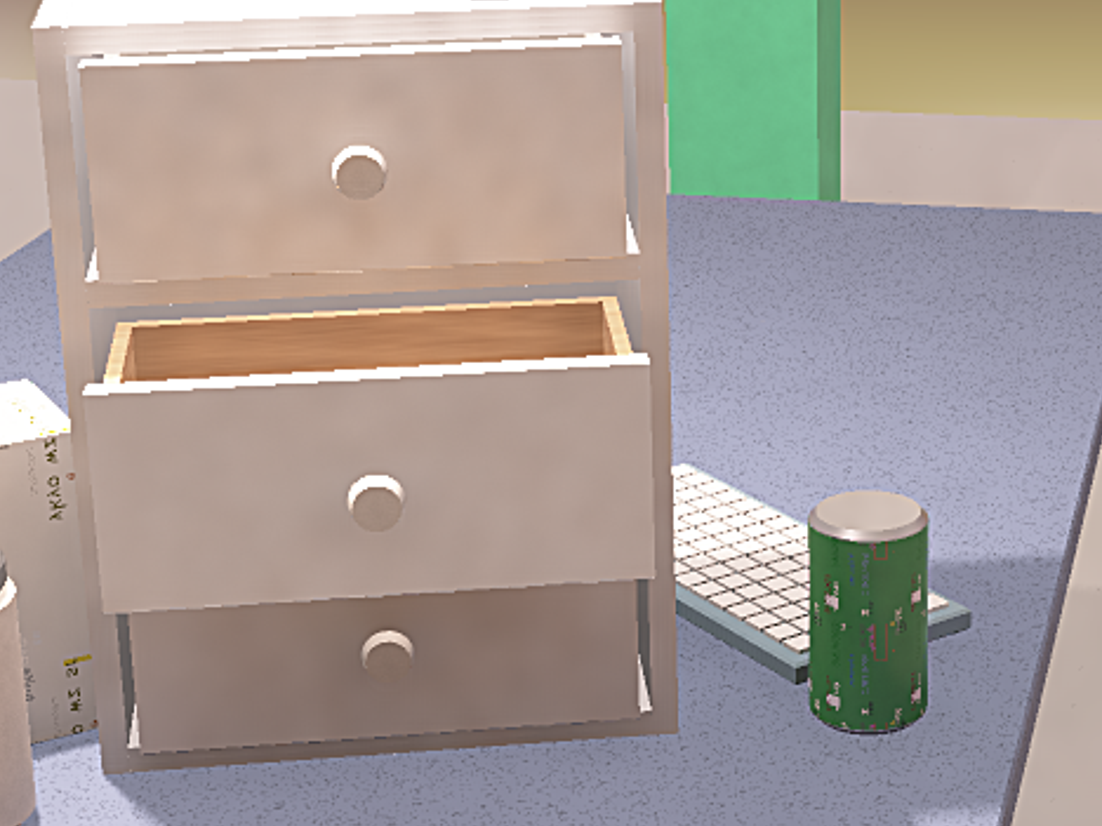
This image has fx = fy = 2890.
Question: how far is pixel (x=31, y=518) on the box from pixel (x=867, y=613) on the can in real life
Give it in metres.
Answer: 0.45 m

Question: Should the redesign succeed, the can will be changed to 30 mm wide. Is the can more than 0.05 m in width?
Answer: yes

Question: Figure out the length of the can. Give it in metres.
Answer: 0.13 m

